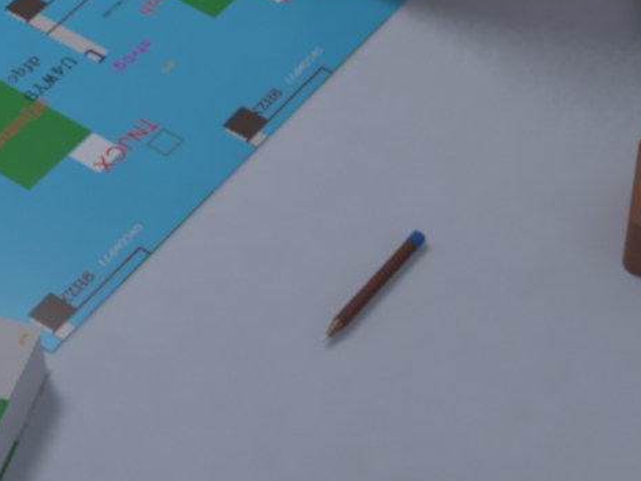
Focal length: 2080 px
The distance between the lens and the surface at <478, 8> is 120.8 cm.
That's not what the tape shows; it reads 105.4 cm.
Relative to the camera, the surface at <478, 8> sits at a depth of 105.4 cm.
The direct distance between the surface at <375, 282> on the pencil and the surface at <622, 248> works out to 11.6 cm.
